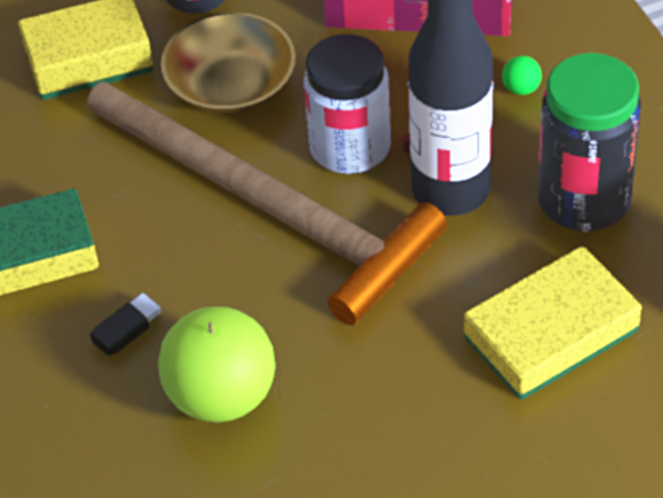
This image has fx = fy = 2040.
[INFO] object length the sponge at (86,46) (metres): 0.09
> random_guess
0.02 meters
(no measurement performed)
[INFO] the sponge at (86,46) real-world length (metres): 0.09
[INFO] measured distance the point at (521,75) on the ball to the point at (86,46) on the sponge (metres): 0.34
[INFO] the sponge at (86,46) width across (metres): 0.07
